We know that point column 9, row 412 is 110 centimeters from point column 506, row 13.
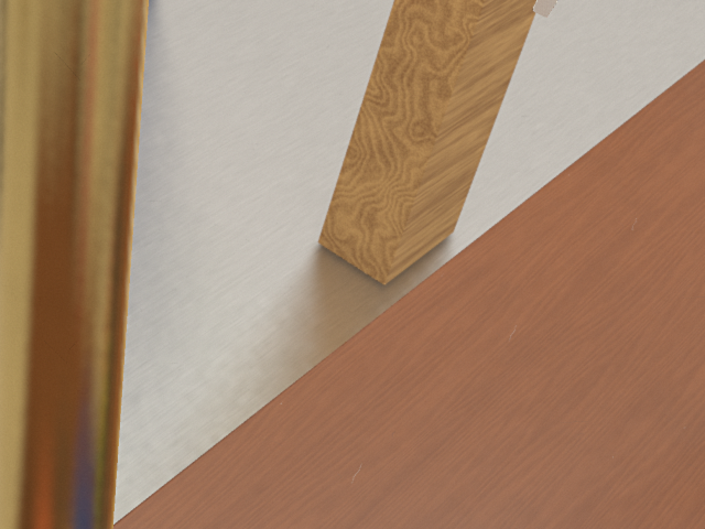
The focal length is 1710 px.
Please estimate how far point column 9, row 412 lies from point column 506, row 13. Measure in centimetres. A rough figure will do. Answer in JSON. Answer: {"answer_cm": 110}
